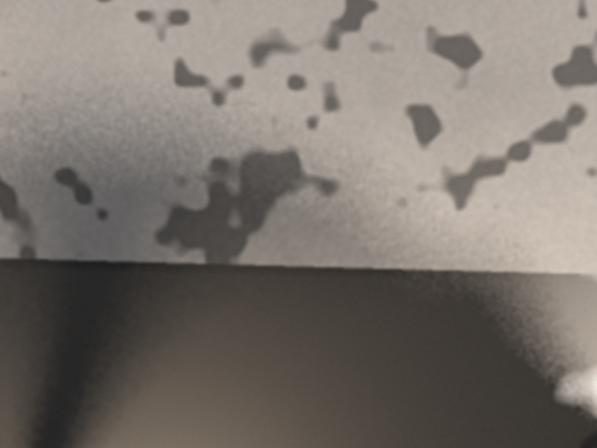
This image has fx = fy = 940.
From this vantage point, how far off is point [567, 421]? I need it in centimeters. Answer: 12.4
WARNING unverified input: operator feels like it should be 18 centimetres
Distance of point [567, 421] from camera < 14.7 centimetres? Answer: yep
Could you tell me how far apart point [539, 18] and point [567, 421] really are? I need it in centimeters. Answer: 5.3
